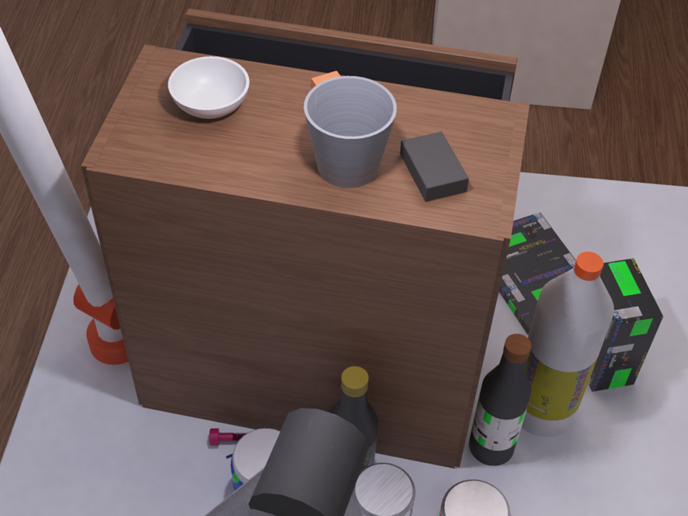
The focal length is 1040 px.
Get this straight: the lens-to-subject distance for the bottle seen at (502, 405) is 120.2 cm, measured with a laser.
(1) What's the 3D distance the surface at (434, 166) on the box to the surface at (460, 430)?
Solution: Around 37.8 cm.
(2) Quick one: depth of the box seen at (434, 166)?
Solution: Around 99.9 cm.
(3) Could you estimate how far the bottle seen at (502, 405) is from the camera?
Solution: 120.2 cm.
